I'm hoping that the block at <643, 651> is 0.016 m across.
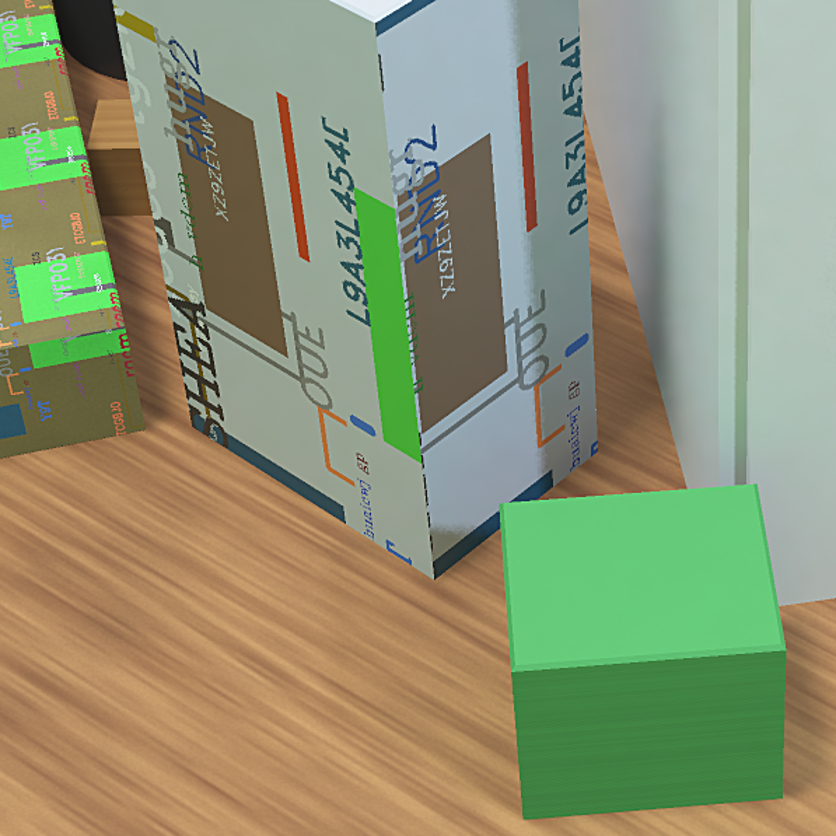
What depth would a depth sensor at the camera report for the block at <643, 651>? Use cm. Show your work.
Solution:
Physical span ≈ 5.8 cm
Edge pixels: (510, 661), (783, 639)
Apparent span = √((783 − 510)² + (661 − 639)²) = 274 px
Focal length ≈ 2670 px
Depth = focal length × physical span / apparent span = 2670 × 5.8 / 274 = 56.5 cm
